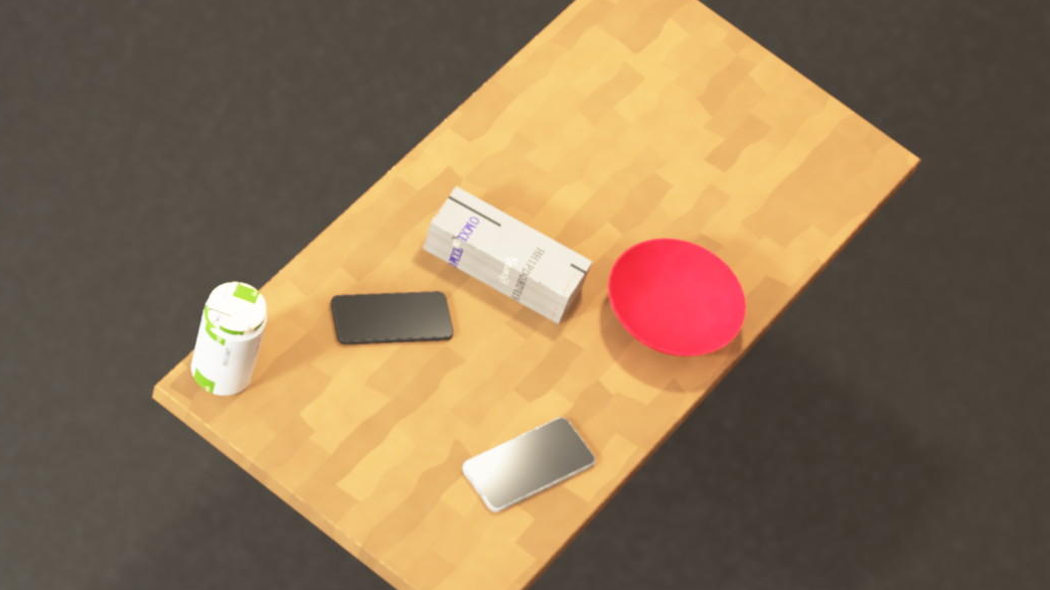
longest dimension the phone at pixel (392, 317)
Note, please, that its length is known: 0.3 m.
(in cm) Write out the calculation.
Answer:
Actual size ≈ 30.0 cm (from the question)
Answer: 30.0 cm
